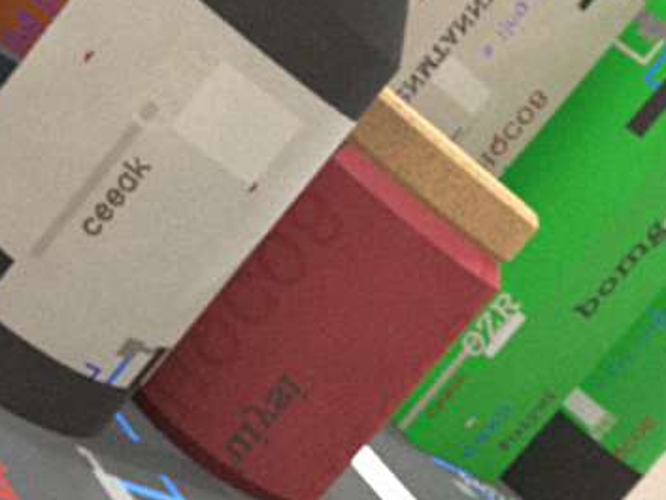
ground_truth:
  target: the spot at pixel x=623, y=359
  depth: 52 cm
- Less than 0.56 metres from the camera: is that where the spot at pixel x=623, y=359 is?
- Yes
